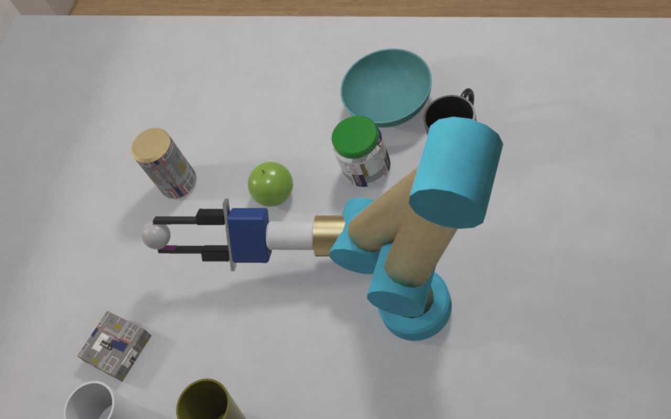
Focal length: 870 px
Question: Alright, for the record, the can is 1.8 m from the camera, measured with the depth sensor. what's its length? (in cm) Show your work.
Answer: Depth = 180.0 cm (from the question)
Edge pixels: (141, 132), (187, 194)
Apparent size = sqrt((187 - 141)**2 + (194 - 132)**2) = 77 px
Real size = depth * apparent size / focal length = 180.0 * 77 / 870 = 15.9 cm
